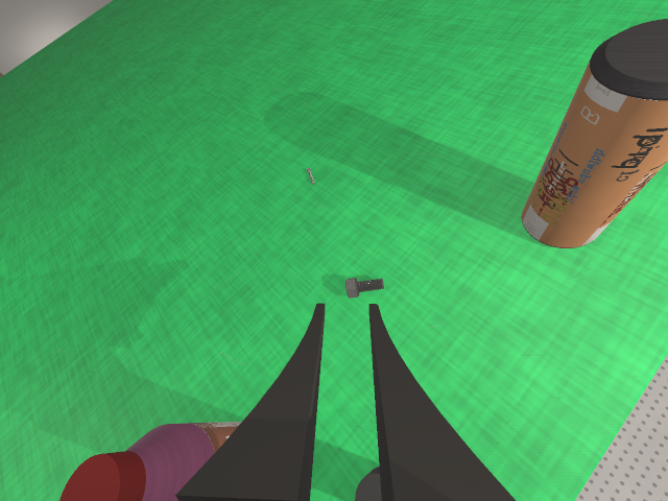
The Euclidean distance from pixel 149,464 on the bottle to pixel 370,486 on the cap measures 0.115 m.
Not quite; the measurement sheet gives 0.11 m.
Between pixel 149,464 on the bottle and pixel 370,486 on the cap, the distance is 0.11 m.
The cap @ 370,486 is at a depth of 0.159 m.
